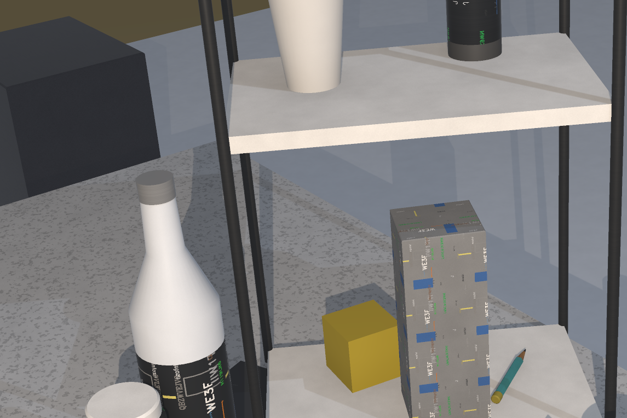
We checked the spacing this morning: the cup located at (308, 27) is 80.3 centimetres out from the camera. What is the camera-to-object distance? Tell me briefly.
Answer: The depth is 80.3 centimetres.
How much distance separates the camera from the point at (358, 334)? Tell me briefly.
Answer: 94 centimetres.
